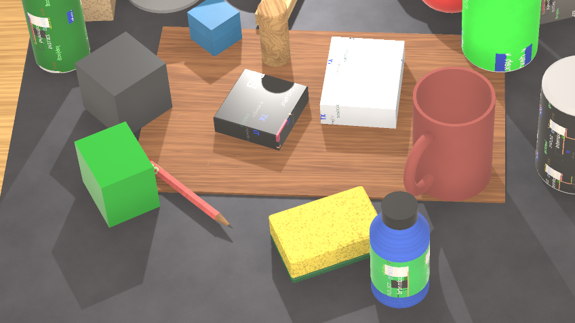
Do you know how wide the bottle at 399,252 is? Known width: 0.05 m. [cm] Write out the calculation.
Actual size = 5.0 cm (as stated)
Answer: 5.0 cm
